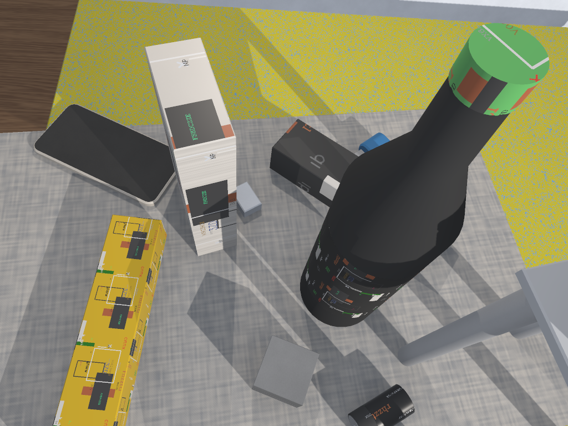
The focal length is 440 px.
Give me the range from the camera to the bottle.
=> 213 millimeters.
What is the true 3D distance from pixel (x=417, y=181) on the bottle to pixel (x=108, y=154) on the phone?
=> 353 millimeters.
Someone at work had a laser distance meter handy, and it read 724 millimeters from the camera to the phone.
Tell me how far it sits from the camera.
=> 724 millimeters.
